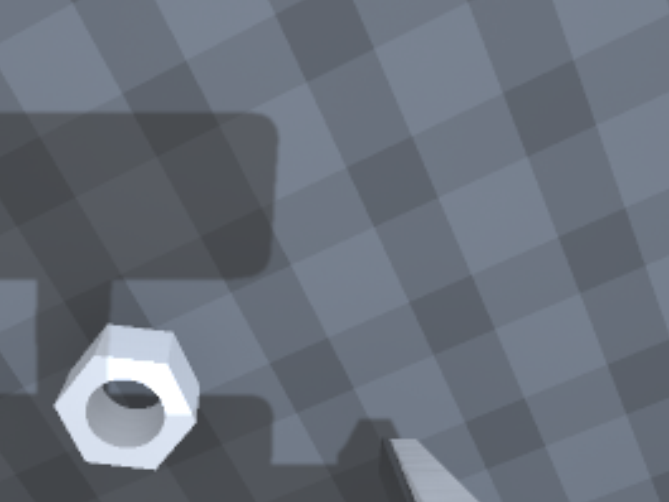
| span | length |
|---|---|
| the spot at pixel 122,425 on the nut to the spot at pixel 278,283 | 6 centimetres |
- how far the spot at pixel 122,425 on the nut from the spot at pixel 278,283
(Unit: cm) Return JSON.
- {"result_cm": 6}
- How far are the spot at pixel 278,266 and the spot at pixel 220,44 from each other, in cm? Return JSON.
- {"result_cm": 6.2}
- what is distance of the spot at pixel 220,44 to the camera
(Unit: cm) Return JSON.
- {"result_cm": 14.7}
